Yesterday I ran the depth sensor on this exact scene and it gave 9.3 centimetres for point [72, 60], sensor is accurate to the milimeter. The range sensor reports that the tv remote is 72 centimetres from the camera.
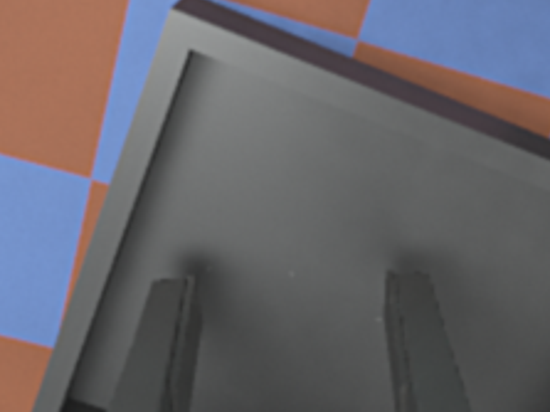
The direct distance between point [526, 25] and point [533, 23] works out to 0.1 centimetres.
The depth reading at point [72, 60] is 9.3 centimetres.
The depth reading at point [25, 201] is 10.2 centimetres.
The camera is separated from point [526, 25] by 8.9 centimetres.
